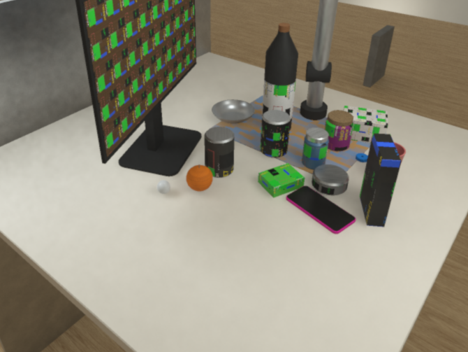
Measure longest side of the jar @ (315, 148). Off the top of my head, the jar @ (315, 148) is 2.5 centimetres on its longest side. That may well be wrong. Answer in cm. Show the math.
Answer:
Distance from the camera: about 111.6 cm
Edge pixels: (312, 169), (318, 128)
Size in pixels = sqrt((318 - 312)^2 + (169 - 128)^2) = 41 px
Focal length: about 440 px
Real size = distance from the camera * size in pixels / focal length = 111.6 * 41 / 440 = 10.4 cm
